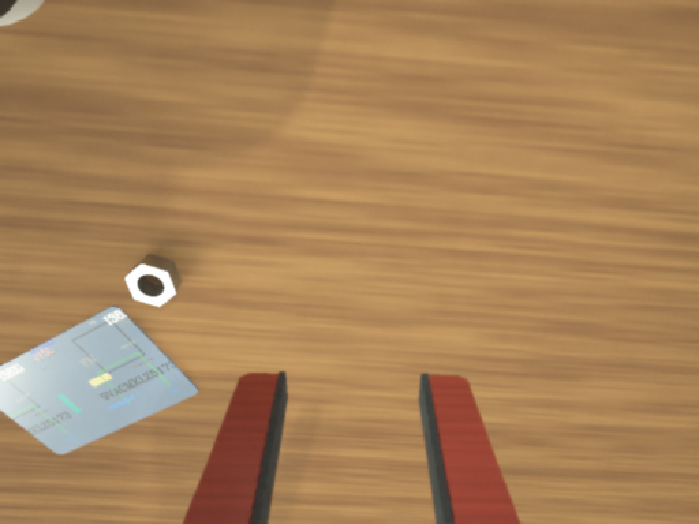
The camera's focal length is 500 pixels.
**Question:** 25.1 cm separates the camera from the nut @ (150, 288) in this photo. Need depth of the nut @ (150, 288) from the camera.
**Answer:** 25.1 cm

